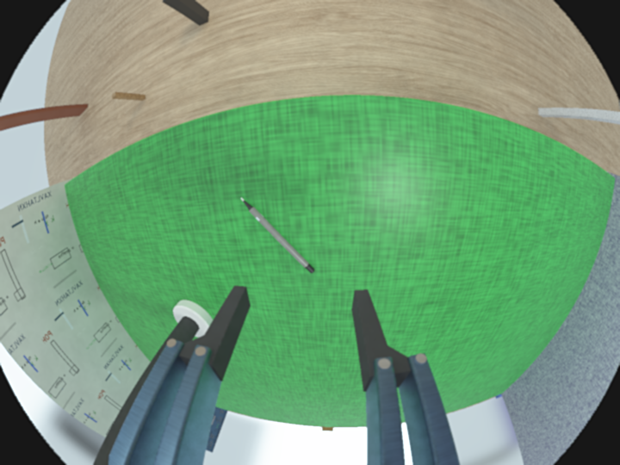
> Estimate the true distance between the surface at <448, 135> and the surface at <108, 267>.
Roughly 28.8 inches
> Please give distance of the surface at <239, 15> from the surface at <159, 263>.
Roughly 55.2 inches
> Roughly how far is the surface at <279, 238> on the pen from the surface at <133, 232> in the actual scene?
Roughly 11.7 inches
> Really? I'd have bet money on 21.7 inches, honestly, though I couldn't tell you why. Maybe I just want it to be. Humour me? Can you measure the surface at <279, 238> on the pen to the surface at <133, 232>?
Roughly 11.7 inches
